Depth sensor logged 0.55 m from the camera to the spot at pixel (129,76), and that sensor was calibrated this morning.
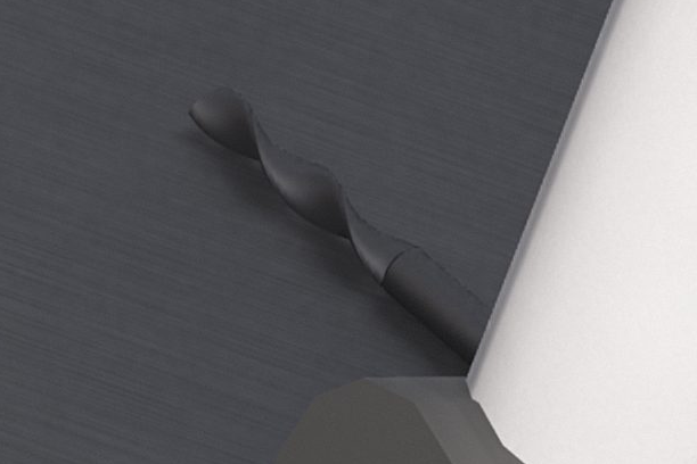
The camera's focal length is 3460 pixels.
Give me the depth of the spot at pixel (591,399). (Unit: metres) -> 0.293 m
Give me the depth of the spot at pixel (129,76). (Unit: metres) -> 0.55 m
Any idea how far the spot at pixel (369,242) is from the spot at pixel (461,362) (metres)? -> 0.024 m
